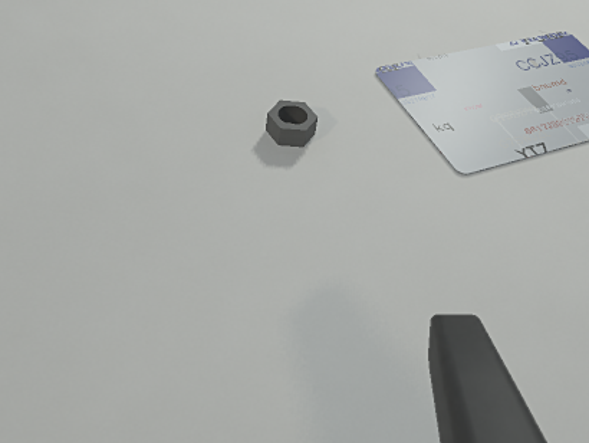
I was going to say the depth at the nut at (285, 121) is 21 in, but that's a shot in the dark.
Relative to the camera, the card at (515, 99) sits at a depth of 10.6 in.
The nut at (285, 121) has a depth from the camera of 9.8 in.
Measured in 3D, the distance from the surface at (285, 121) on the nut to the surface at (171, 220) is 2.1 in.
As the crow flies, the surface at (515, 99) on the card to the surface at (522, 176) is 1.4 in.
